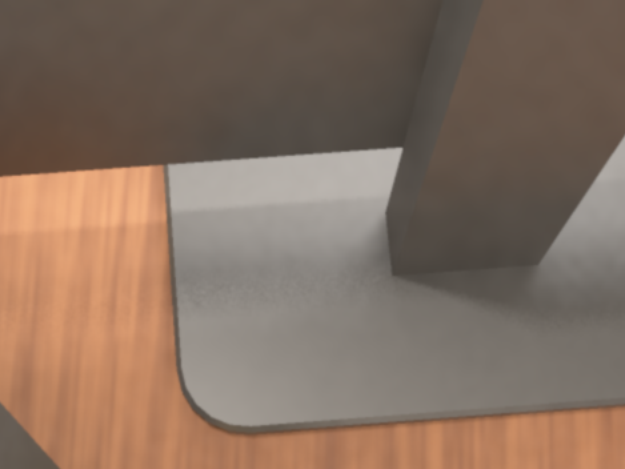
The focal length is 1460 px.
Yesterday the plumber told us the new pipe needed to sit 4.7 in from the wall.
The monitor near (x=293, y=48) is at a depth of 16.1 in.
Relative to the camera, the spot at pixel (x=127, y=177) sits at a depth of 22.3 in.
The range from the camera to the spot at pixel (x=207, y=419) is 20.8 in.
